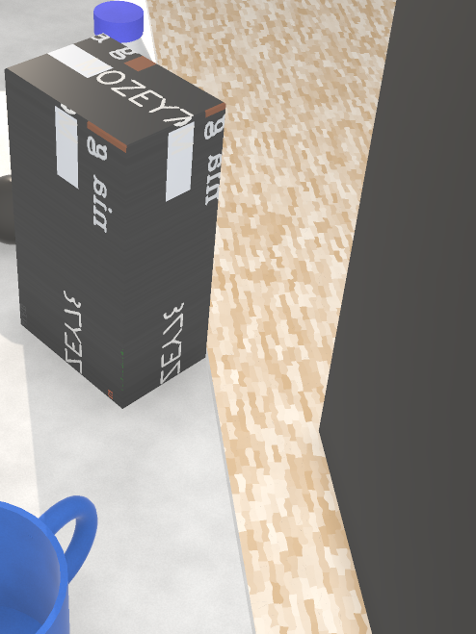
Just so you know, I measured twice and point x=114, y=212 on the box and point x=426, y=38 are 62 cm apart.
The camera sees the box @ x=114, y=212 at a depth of 39.3 cm.
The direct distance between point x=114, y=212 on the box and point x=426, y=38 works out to 62 cm.
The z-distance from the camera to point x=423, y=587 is 100.7 cm.
